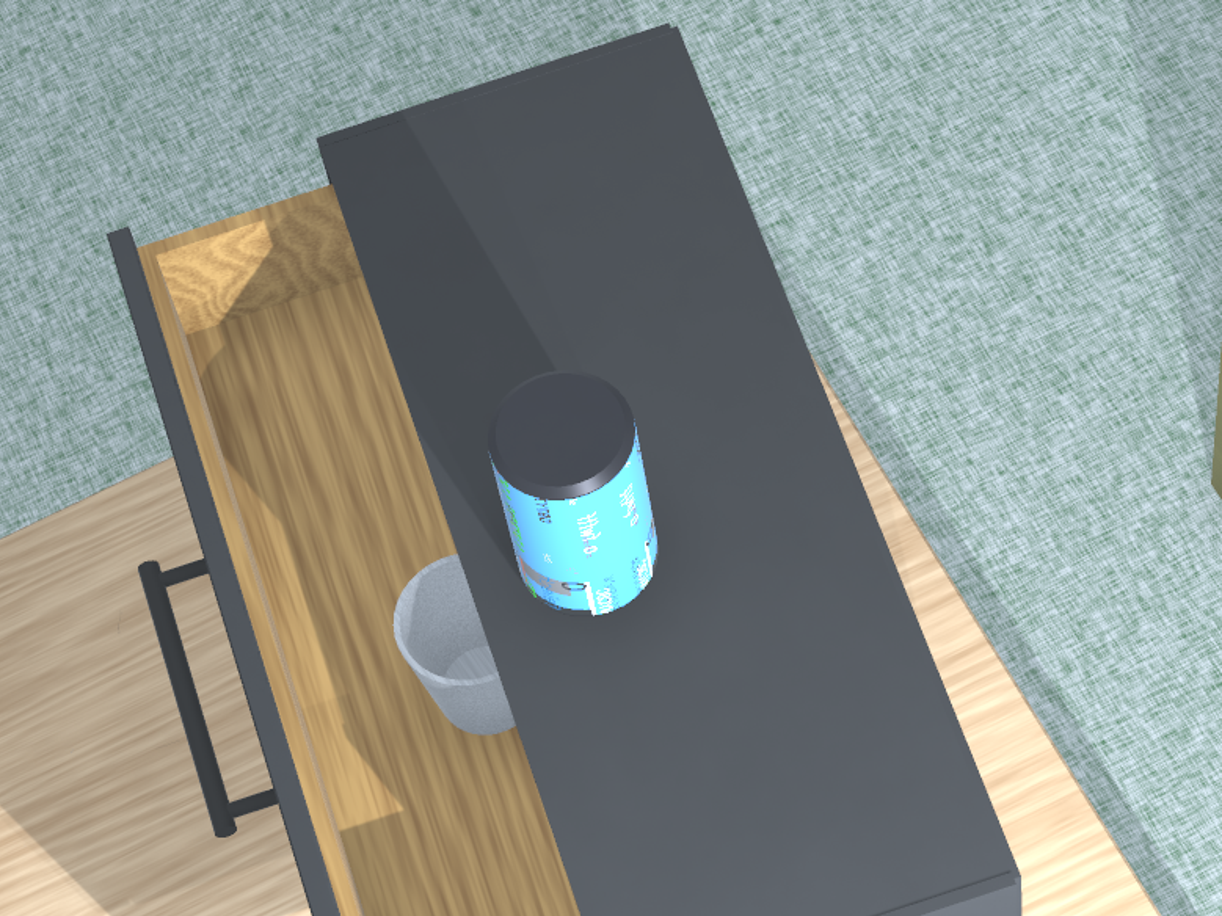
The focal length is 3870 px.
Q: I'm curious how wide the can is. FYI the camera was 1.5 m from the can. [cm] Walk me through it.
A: Distance ~ 150.0 cm (from the question)
Opposite edges: (504, 511), (644, 476)
Size in pixels = sqrt((644 - 504)**2 + (511 - 476)**2) = 144 px
True size = distance * size in pixels / focal length = 150.0 * 144 / 3870 = 5.6 cm
